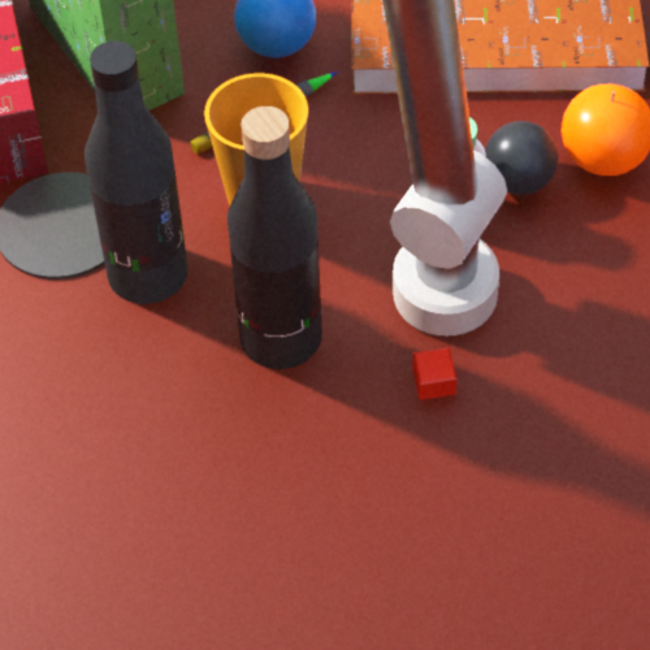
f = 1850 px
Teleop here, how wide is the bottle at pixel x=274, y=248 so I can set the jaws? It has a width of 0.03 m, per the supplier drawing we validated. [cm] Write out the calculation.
Physical size = 3.0 cm (as stated)
No estimate is needed, so the answer is 3.0 cm.
